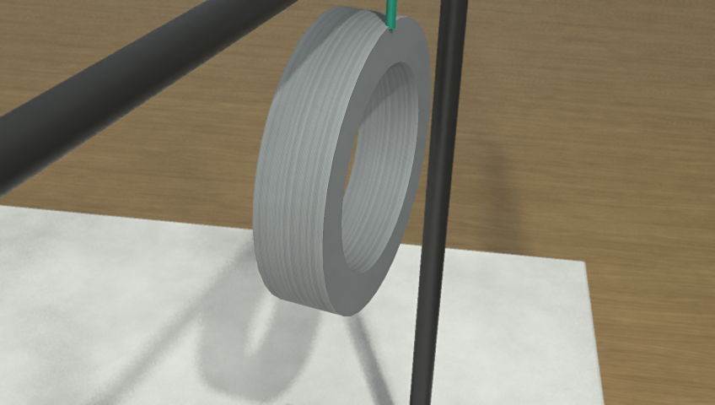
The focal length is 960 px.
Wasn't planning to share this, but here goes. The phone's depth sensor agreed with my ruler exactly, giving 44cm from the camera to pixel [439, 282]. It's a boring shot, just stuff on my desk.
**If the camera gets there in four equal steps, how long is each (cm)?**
Going by the figure you gave, it's 11cm.

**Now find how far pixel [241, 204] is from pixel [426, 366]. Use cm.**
Straight line: 199.8cm.

